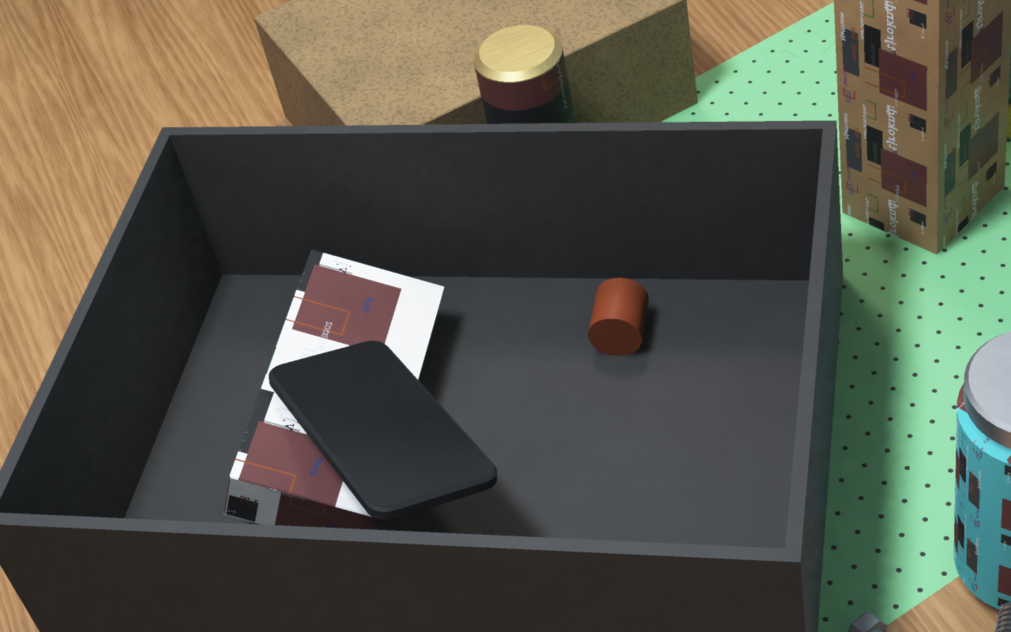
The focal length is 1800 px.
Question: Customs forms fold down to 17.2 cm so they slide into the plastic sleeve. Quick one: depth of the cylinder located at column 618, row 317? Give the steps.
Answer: Actual span ≈ 4.5 cm
Edge pixels: (611, 354), (626, 279)
Span in the image = √((626 - 611)² + (354 - 279)²) = 76 px
Depth = focal length × actual span / span in the image = 1800 × 4.5 / 76 = 106.6 cm
